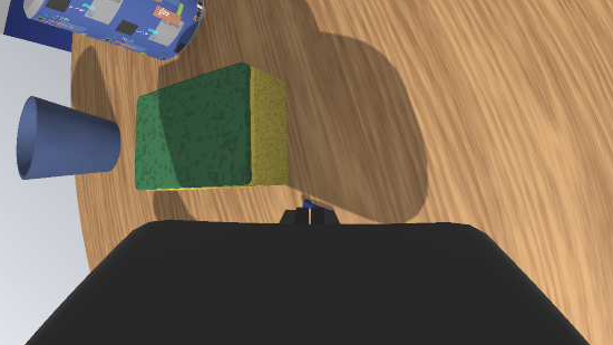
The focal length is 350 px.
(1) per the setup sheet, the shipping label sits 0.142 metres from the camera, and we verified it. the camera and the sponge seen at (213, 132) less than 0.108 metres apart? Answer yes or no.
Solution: No
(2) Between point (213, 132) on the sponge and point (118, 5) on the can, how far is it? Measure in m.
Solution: About 0.106 metres
